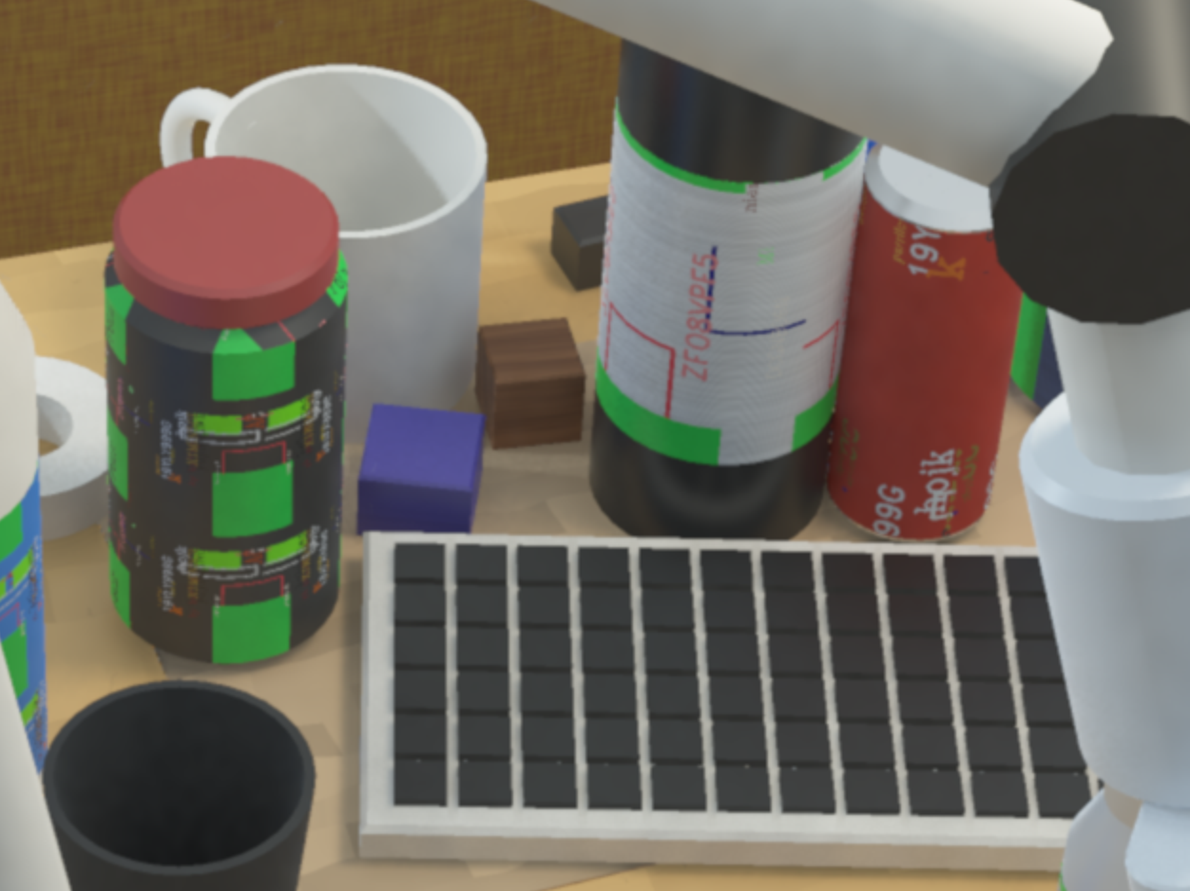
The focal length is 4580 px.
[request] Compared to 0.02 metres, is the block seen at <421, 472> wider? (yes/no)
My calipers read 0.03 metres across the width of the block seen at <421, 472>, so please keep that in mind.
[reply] yes
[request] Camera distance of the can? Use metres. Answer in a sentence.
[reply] The distance from the camera to the can is 1.1 metres.
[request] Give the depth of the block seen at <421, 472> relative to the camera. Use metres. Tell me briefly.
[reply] The depth at the block seen at <421, 472> is 1.13 metres.
